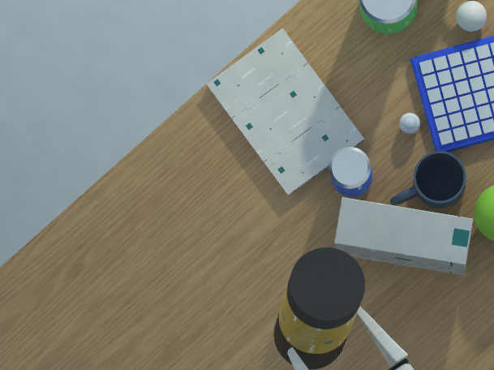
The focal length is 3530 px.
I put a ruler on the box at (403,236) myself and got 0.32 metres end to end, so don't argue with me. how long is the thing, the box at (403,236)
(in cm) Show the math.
True size = 32.0 cm (from the question)
Answer: 32.0 cm
